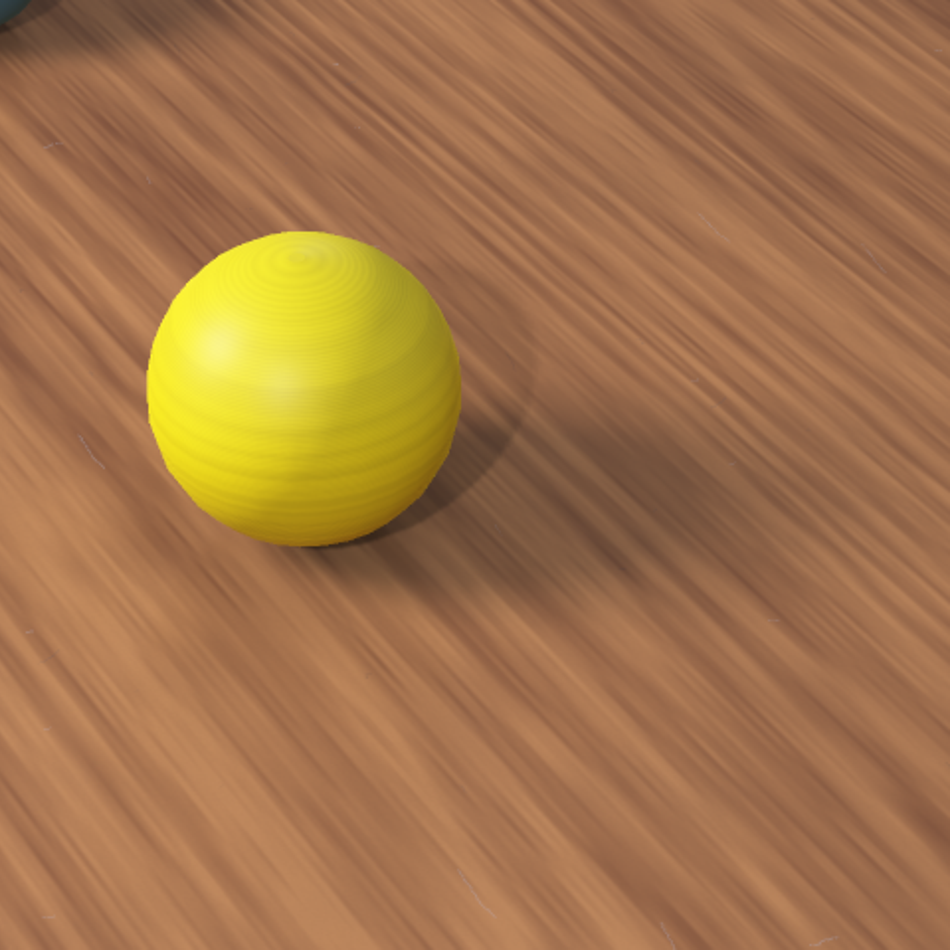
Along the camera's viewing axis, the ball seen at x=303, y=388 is 73.2 centimeters out.
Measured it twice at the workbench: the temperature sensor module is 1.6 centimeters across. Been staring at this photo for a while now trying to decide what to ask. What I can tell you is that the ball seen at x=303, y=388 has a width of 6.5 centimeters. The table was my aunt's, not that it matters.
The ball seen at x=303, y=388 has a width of 6.5 centimeters.
